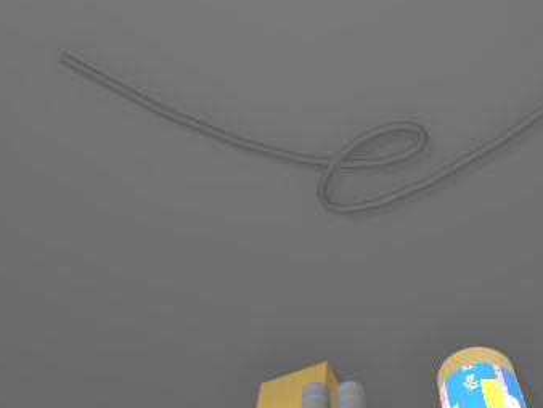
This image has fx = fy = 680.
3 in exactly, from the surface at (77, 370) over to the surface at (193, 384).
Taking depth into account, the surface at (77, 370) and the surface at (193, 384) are 3 in apart.
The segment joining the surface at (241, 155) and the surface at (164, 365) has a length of 6 in.
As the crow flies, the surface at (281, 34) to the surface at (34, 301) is 9 in.
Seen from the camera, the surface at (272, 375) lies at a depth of 17 in.
